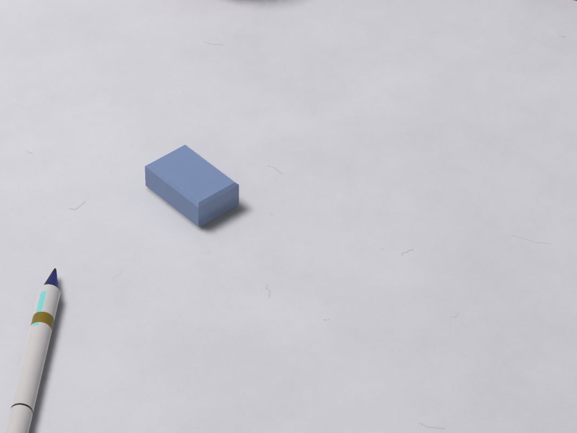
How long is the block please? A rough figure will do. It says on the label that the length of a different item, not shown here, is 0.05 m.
Along its longest axis, the block measures 0.04 m.
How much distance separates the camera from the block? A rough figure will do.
Measured from the camera, the block is 1.03 m away.
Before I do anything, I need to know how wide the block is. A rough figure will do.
The block measures 0.03 m across.
